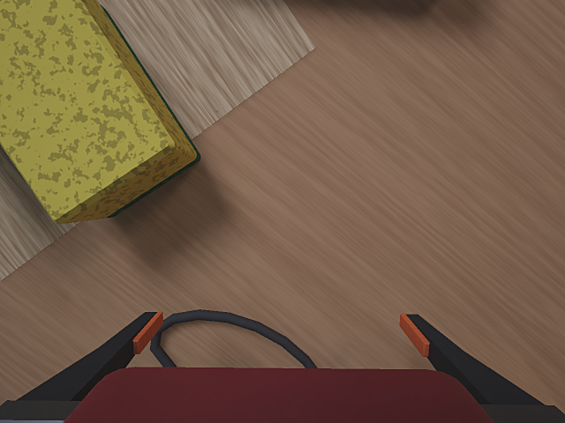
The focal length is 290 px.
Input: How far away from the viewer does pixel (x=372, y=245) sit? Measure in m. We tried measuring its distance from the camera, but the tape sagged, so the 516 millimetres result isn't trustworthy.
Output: 0.15 metres
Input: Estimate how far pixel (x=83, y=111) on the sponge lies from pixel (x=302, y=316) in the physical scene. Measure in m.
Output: 0.132 metres
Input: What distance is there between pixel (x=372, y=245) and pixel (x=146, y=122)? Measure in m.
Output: 0.116 metres
